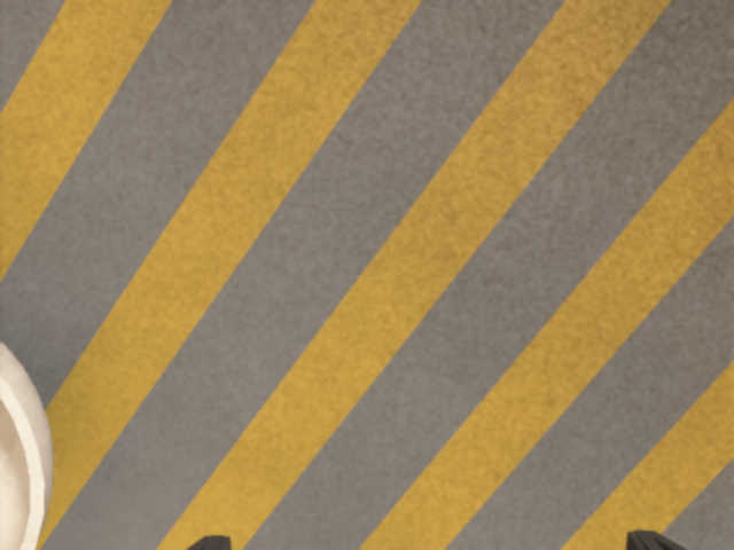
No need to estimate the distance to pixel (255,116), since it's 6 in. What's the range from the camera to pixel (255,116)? Based on your figure, 6 in.
